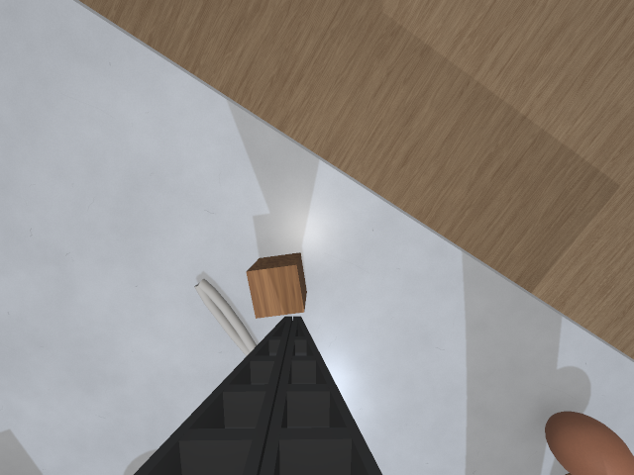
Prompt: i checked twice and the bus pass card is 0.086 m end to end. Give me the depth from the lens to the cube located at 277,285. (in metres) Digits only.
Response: 0.136

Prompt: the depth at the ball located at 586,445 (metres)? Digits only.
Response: 0.154

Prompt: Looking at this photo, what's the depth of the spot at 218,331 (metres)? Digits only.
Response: 0.175

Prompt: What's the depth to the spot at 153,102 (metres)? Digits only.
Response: 0.147

